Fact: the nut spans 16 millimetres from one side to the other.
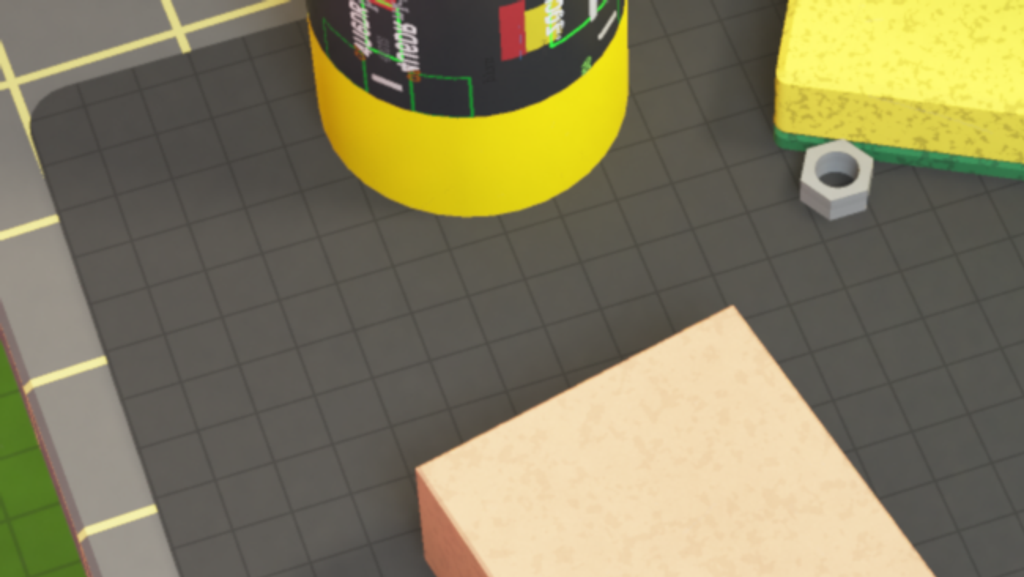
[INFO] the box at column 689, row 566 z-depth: 808 millimetres
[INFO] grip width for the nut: 16 millimetres
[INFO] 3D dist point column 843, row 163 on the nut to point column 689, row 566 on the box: 141 millimetres
